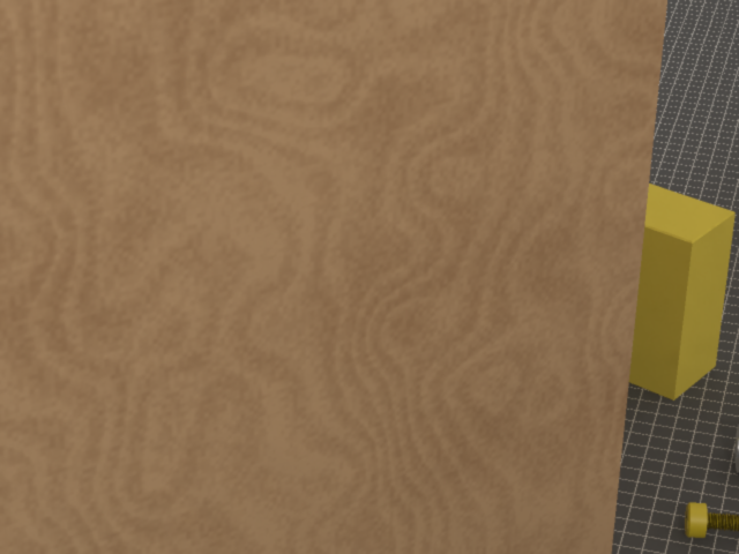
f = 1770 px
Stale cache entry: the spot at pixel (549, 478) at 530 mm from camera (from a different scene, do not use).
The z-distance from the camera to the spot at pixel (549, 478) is 676 mm.
